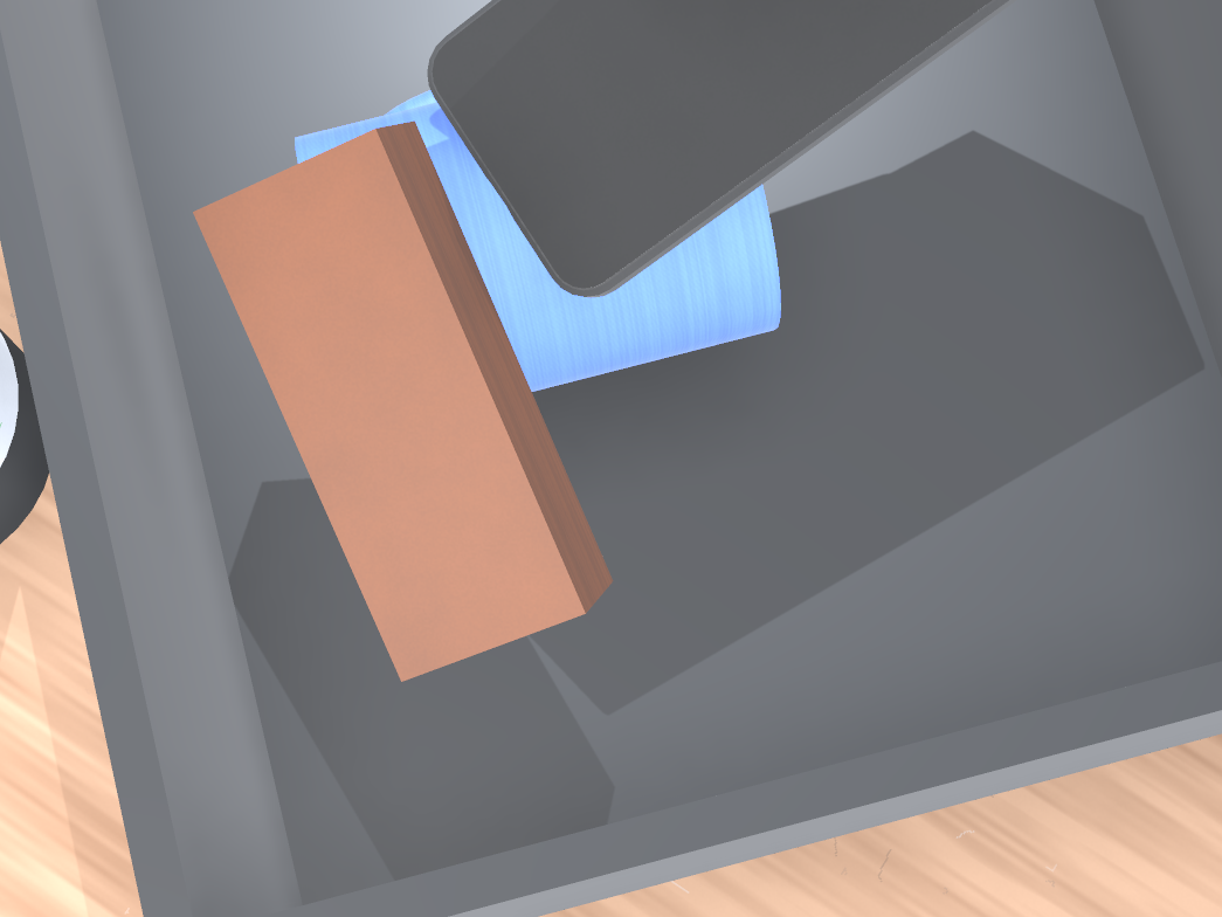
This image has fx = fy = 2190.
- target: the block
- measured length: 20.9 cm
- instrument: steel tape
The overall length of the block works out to 20.9 cm.
